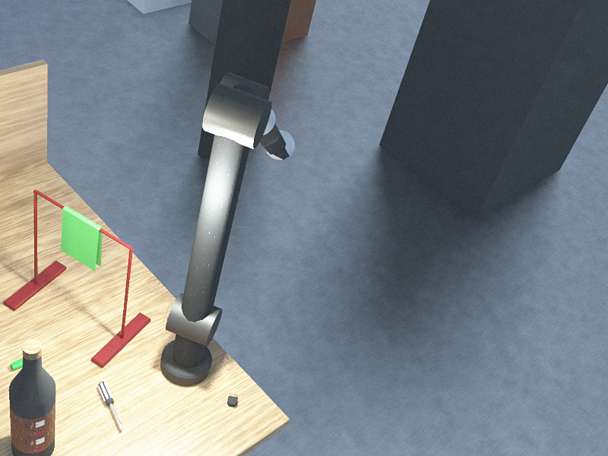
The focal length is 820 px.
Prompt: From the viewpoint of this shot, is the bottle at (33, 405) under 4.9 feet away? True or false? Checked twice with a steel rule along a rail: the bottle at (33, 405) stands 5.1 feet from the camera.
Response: false

